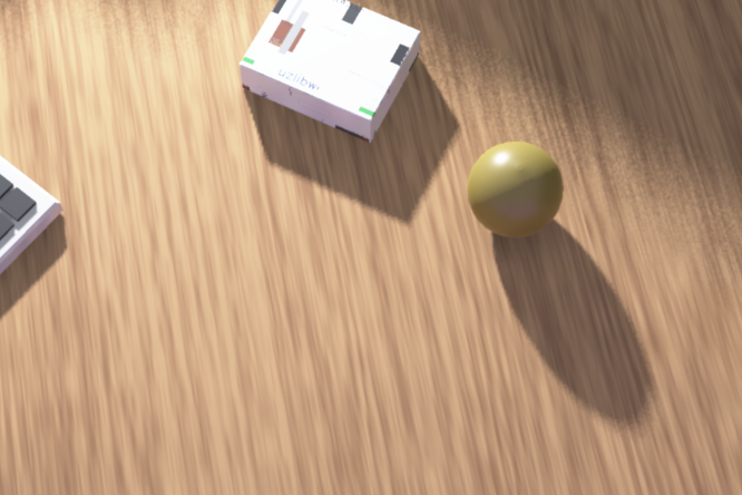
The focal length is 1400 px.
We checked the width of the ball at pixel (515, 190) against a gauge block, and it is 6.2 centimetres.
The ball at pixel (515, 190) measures 6.2 centimetres across.
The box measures 10.5 centimetres across.
